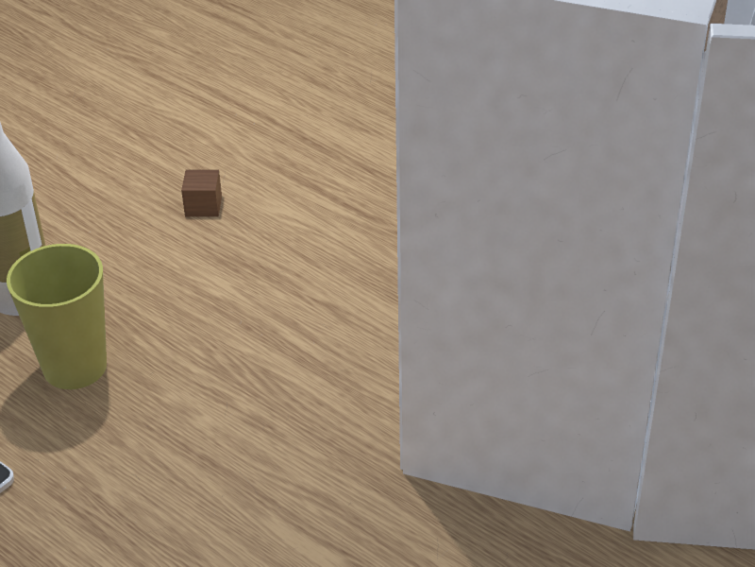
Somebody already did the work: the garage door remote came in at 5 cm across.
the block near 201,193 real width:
4 cm
